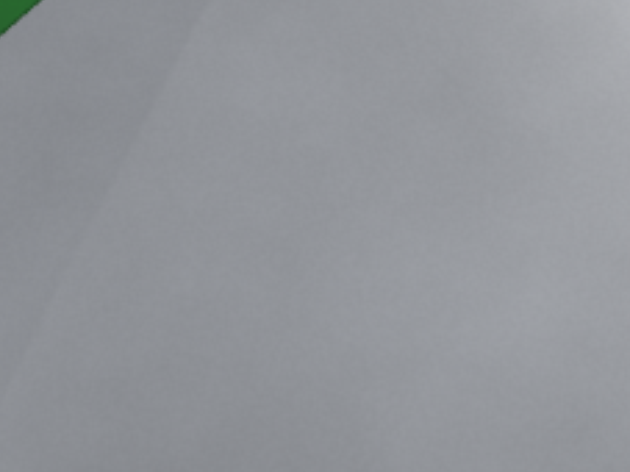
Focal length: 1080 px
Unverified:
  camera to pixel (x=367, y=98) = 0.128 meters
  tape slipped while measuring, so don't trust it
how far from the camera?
0.171 meters.
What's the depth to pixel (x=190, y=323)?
0.16 meters.
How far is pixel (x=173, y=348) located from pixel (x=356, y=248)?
0.031 meters.
